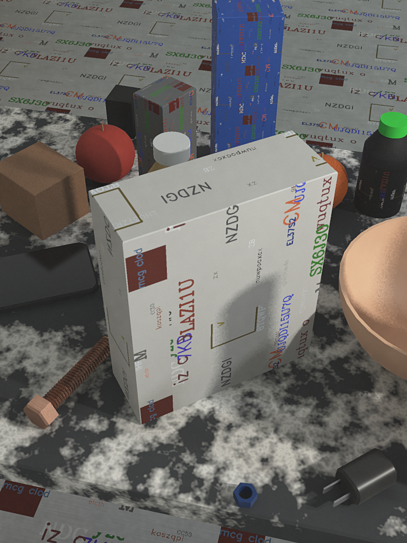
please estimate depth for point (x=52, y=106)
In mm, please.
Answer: 2103 mm
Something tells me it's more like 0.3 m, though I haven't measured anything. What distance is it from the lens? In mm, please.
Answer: 2103 mm
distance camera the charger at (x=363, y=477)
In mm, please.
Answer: 544 mm
